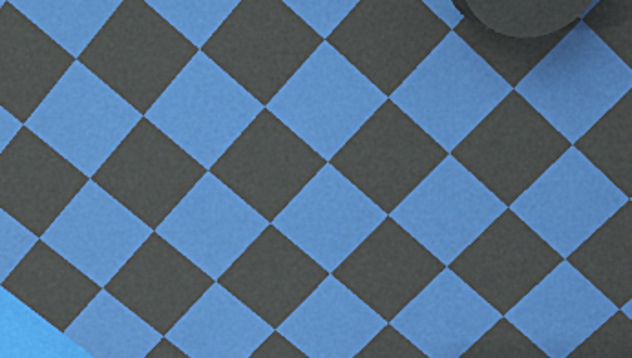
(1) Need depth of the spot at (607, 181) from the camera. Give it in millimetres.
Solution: Somewhere near 187 millimeters.
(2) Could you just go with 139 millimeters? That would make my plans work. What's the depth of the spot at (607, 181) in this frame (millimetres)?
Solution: Close to 187 millimeters.
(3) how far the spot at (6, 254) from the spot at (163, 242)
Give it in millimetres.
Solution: Around 32 millimeters.
